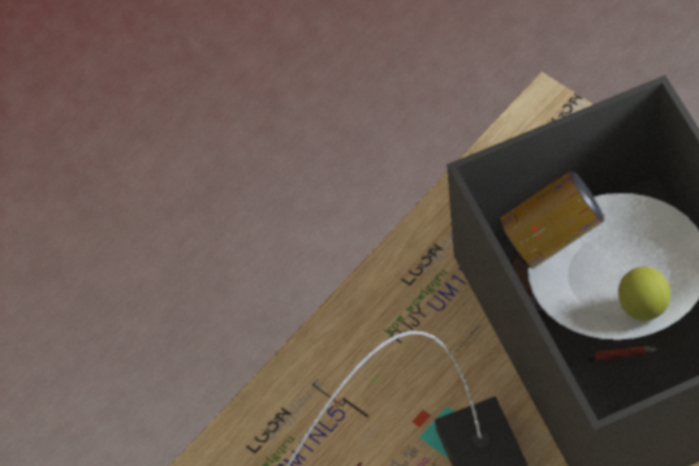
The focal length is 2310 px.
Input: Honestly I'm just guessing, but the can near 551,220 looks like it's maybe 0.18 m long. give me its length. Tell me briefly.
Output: 0.11 m, roughly.
